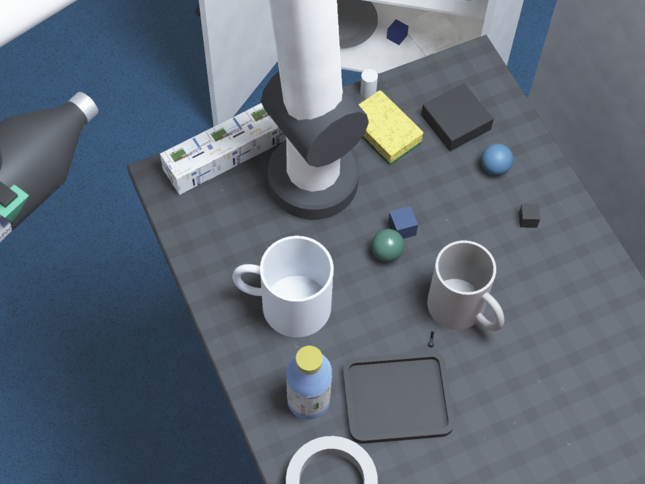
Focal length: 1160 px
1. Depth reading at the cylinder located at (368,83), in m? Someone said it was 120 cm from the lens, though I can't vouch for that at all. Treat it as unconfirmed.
The cylinder located at (368,83) sits about 1.6 metres away.
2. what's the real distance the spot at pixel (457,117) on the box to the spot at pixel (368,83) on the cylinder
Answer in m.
roughly 0.13 metres
